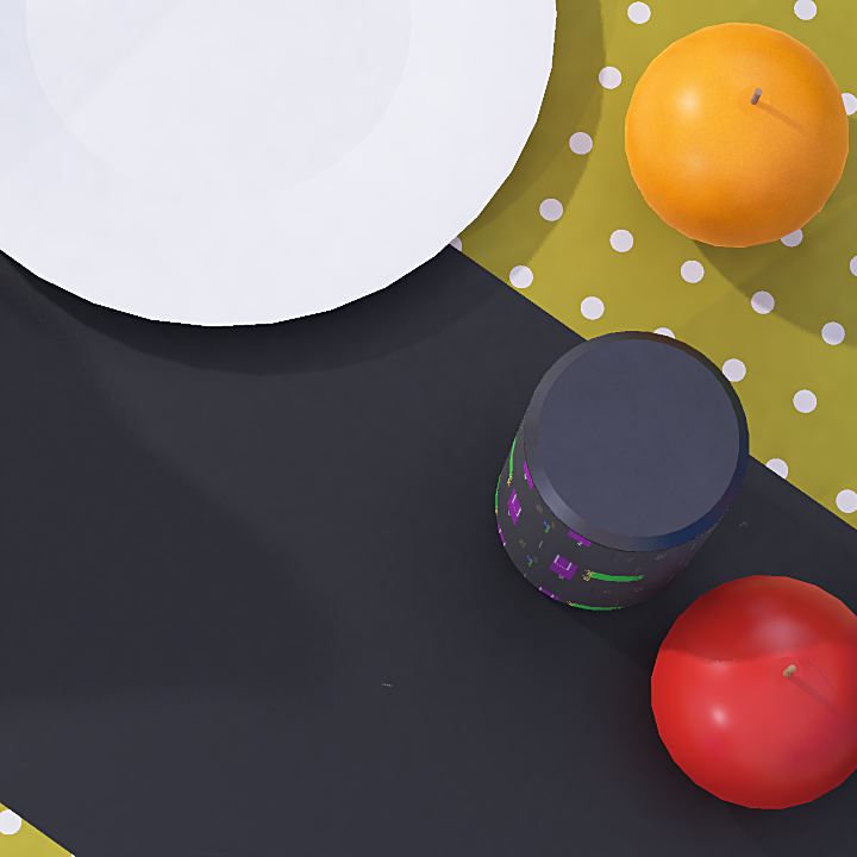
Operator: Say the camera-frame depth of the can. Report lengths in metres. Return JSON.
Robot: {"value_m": 1.091}
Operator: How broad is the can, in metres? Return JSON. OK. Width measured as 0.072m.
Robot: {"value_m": 0.072}
